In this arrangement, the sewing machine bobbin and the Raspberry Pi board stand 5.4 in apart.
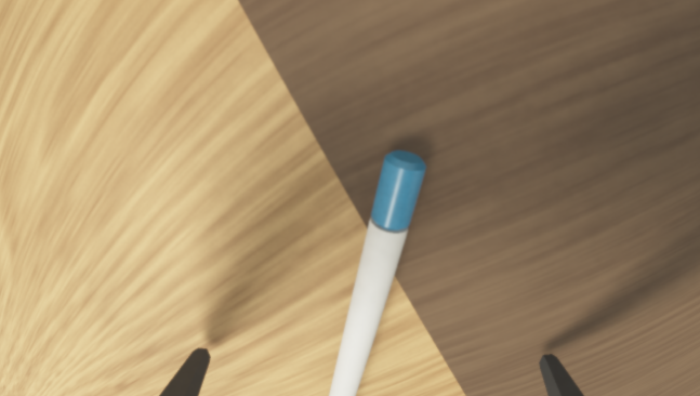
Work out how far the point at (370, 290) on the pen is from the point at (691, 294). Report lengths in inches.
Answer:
4.2 in
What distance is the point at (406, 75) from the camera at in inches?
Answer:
2.5 in
